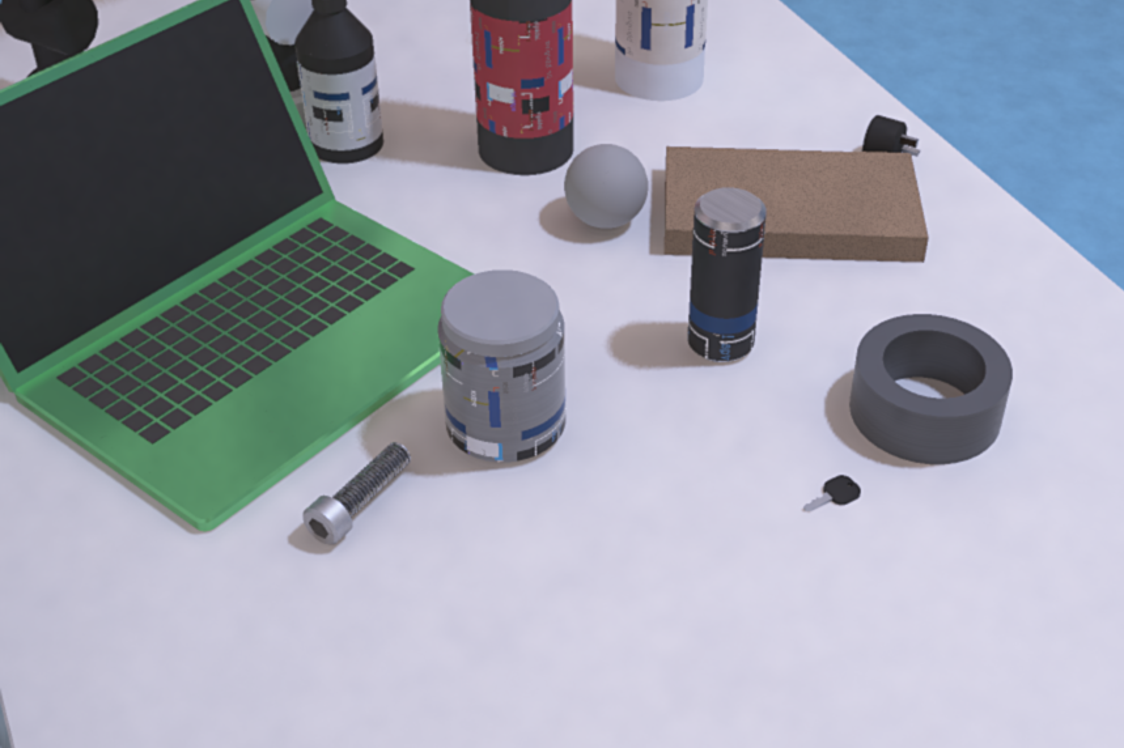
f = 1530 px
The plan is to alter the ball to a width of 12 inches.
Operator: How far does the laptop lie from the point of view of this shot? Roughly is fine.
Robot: About 48 inches
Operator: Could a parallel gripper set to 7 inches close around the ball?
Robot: Yes
